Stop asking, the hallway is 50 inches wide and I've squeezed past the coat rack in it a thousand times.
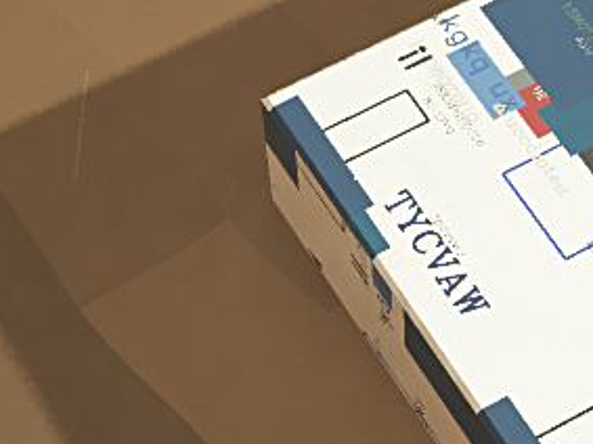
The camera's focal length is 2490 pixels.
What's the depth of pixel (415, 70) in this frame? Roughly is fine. 13 inches
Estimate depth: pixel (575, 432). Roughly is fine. 12 inches
